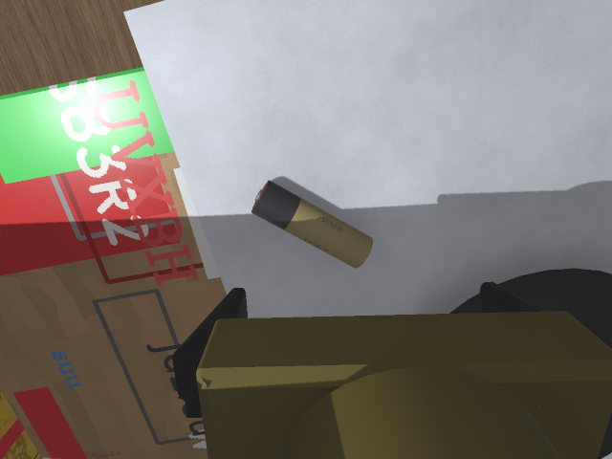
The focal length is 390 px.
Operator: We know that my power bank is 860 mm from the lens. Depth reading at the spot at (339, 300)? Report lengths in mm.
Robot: It's 259 mm away.
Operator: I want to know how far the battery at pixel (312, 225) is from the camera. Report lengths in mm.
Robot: I'd estimate 216 mm.
